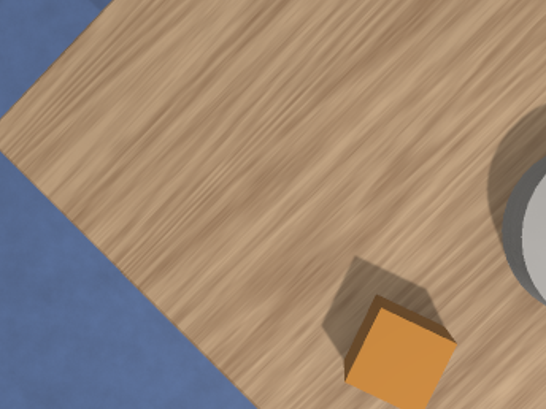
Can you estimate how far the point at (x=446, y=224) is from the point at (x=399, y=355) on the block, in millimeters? ~94 millimetres
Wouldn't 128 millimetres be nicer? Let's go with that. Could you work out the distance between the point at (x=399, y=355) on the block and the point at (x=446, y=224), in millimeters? ~94 millimetres
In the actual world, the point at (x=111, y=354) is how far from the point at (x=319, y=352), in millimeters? ~1075 millimetres
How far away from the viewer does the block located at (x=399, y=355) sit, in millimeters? ~401 millimetres
